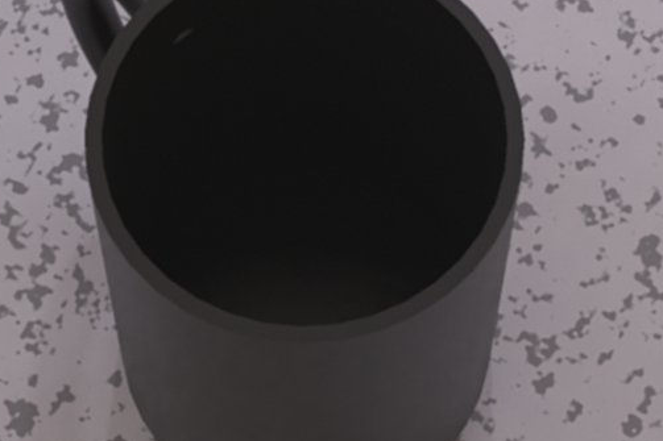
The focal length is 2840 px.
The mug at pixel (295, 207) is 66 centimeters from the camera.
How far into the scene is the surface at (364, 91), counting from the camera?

Roughly 61.7 centimeters.

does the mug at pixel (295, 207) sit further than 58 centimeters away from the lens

Yes.

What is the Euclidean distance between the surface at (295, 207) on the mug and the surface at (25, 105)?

Roughly 7 centimeters.

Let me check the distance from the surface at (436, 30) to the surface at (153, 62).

Roughly 5.8 centimeters.

